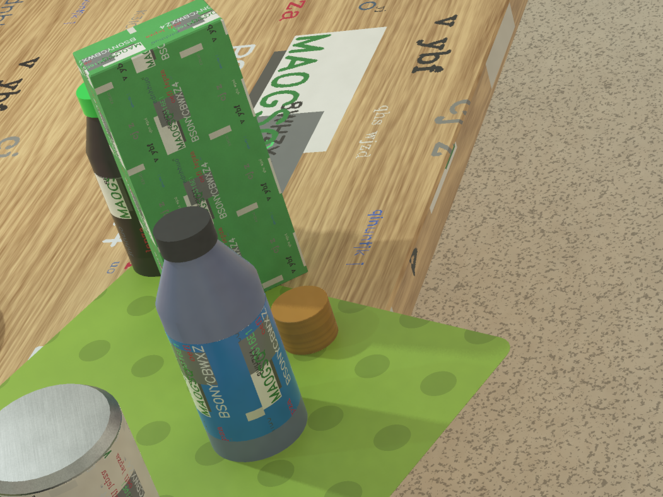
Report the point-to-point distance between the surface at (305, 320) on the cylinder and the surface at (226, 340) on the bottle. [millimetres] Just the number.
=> 102
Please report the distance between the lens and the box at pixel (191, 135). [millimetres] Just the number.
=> 940
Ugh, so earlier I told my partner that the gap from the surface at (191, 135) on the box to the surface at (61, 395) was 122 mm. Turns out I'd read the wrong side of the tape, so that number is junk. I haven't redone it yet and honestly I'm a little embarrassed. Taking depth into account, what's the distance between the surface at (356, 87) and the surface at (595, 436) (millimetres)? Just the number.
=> 689
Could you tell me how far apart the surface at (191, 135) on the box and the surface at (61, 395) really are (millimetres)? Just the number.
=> 211
